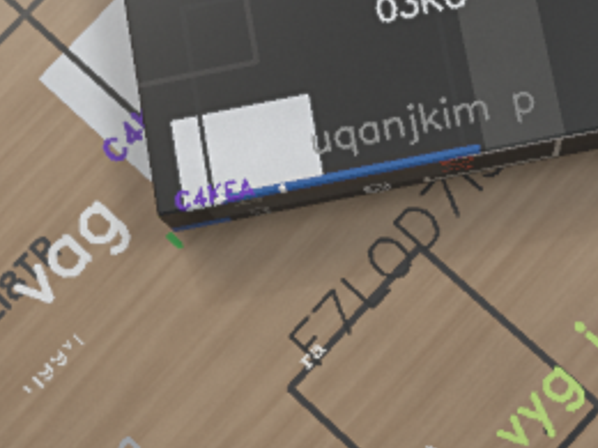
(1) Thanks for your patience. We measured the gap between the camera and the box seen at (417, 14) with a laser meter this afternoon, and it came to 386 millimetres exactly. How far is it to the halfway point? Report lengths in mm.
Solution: 193 millimetres.
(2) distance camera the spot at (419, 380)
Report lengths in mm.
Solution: 388 millimetres.
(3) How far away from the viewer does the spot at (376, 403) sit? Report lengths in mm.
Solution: 388 millimetres.
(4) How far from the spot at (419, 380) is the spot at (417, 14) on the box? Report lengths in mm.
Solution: 103 millimetres.
